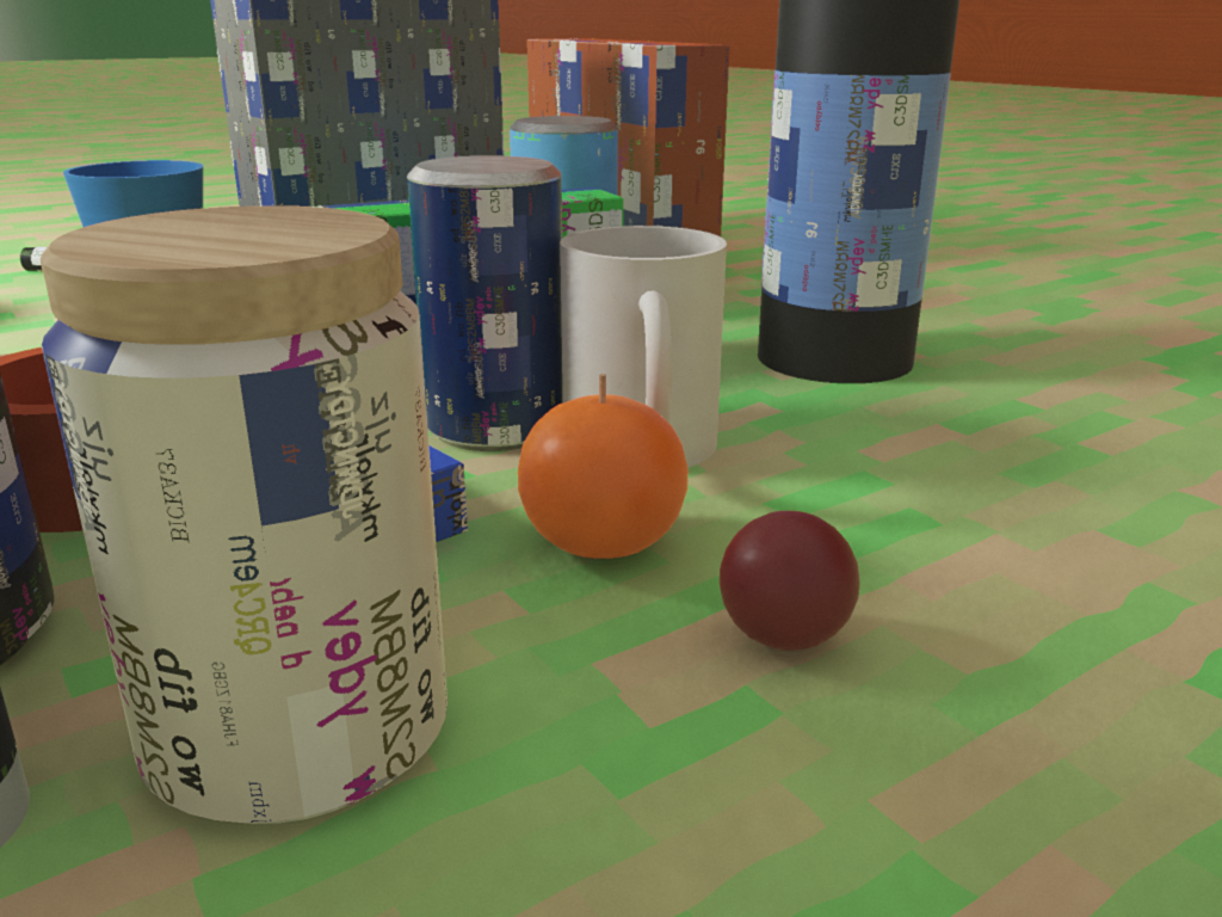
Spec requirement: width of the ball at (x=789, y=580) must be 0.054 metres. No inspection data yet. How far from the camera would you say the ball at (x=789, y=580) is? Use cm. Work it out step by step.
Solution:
Actual span ≈ 4.1 cm
Endpoints: (739, 530), (839, 629)
Apparent span = √((839 − 739)² + (629 − 530)²) = 141 px
Focal length ≈ 1030 px
Distance from the camera = focal length × actual span / apparent span = 1030 × 4.1 / 141 = 30.0 cm
